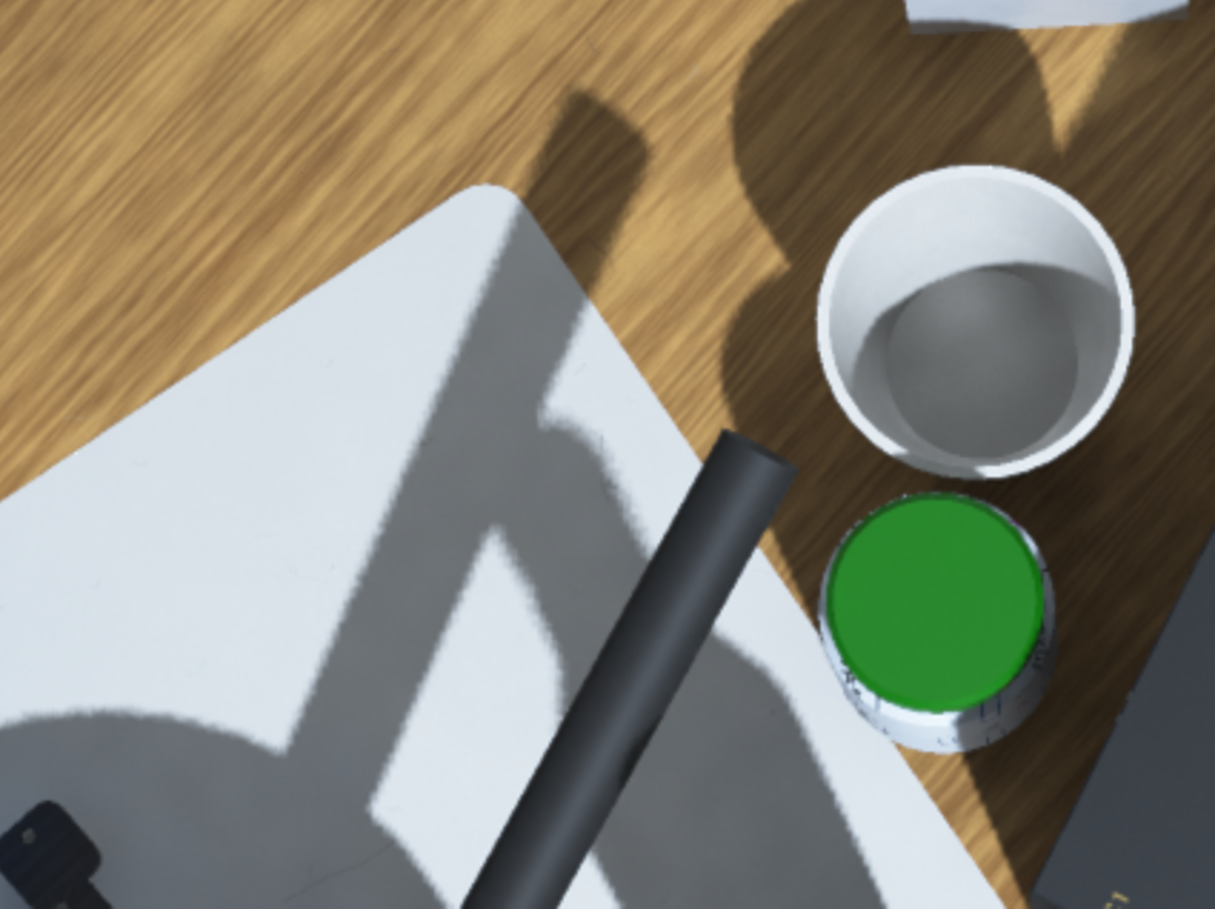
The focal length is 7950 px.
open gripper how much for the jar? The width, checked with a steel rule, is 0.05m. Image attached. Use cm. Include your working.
Real size = 5.0 cm (given)
So the width is 5.0 cm.
